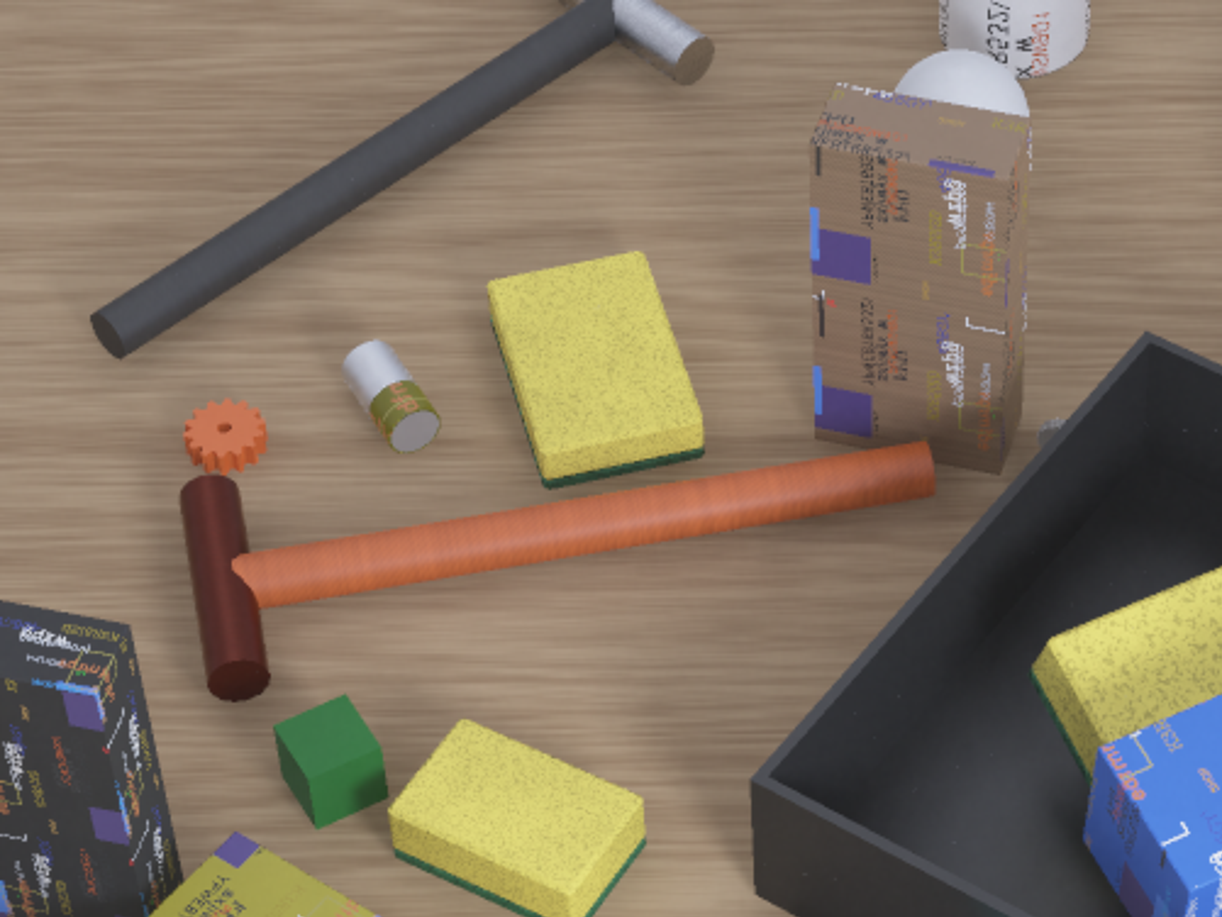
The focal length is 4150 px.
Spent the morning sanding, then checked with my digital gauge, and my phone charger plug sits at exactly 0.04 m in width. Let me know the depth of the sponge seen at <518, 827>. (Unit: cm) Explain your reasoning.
Physical span ≈ 6.3 cm
Opposite edges: (485, 896), (549, 756)
Span in the image = √((549 − 485)² + (896 − 756)²) = 154 px
Depth = focal length × physical span / span in the image = 4150 × 6.3 / 154 = 169.8 cm
